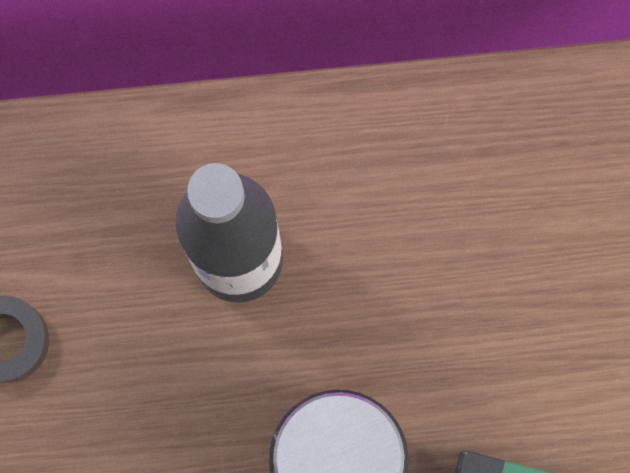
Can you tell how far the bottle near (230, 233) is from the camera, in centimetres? 95 cm.
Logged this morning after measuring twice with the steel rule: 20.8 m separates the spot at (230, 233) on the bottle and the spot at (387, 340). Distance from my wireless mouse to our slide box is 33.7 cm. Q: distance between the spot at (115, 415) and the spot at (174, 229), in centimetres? 13.1 cm.
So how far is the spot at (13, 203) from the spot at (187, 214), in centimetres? 21.3 cm.
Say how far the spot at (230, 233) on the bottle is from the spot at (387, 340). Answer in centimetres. That 20.8 m doesn't fit this picture. I'd estimate 20.8 cm.
